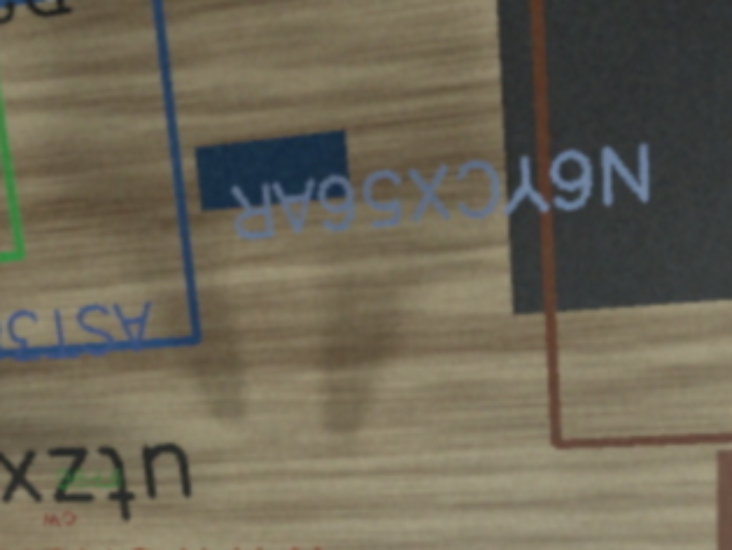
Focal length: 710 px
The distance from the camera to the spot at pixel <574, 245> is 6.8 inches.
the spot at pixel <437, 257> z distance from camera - 6.9 inches.
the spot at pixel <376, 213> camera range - 7 inches.
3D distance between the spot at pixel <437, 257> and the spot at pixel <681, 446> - 2.9 inches.
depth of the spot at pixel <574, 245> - 6.8 inches.
